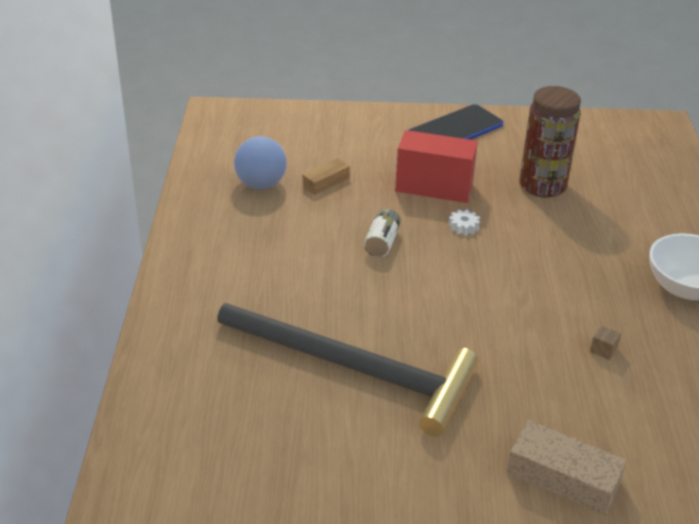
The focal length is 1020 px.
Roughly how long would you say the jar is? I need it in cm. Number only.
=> 15
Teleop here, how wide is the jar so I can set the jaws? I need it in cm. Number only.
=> 6.5
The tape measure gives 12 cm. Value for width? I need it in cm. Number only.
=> 12
